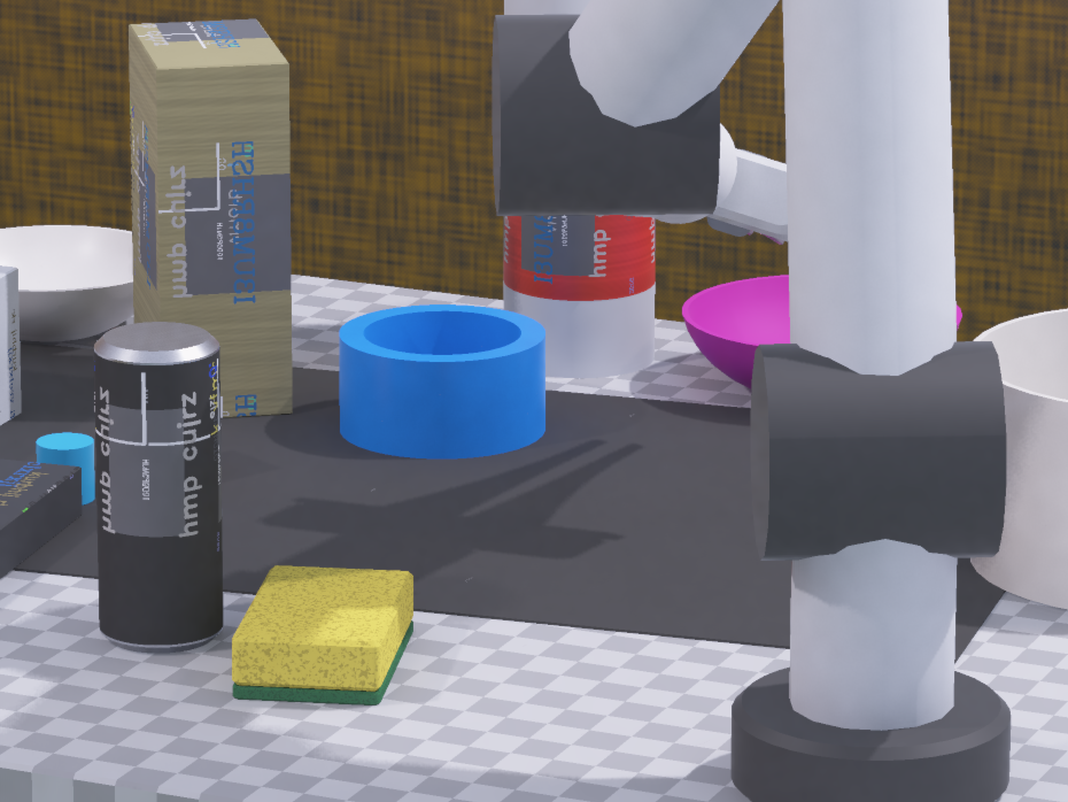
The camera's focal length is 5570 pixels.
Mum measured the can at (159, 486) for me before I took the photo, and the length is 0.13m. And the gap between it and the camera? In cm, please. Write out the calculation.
Physical size = 13.0 cm (from the question)
Edges: (156, 322), (160, 653)
Size in pixels = √((160 − 156)² + (653 − 322)²) = 331 px
Depth = focal length × physical size / size in pixels = 5570 × 13.0 / 331 = 218.8 cm
